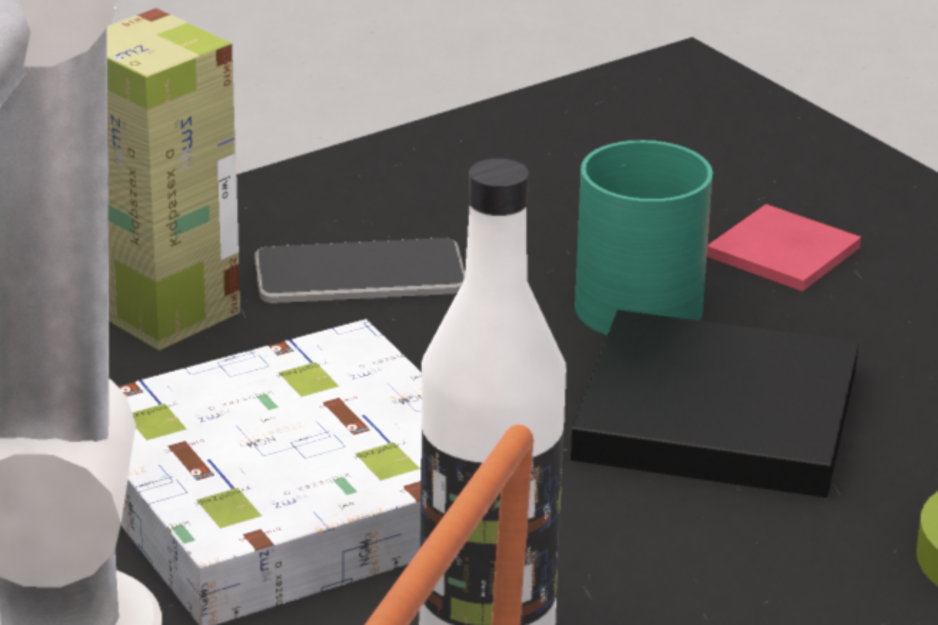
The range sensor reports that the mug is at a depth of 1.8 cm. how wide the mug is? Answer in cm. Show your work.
1.8 cm can't be right, so I'll go by the picture.
Depth ≈ 179.6 cm
Edge pixels: (578, 235), (706, 241)
Size in pixels = √((706 - 578)² + (241 - 235)²) = 128 px
Focal length ≈ 2720 px
Physical size = depth · size in pixels / focal length = 179.6 · 128 / 2720 = 8.5 cm
